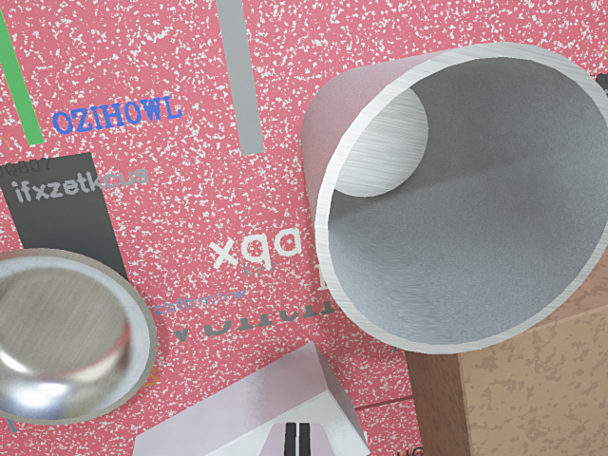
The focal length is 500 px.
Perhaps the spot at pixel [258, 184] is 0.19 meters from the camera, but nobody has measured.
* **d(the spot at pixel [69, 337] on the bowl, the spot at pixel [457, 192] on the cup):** 0.17 meters.
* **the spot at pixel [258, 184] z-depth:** 0.204 meters.
